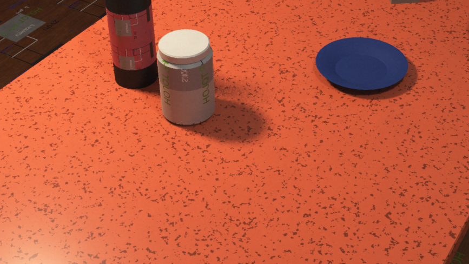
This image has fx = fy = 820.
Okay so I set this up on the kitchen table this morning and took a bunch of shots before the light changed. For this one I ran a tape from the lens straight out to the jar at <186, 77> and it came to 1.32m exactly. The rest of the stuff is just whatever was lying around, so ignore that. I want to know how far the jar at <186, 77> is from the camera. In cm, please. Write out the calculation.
Depth ≈ 132.0 cm (from the question)
There's nothing to calculate: the depth is 132.0 cm.
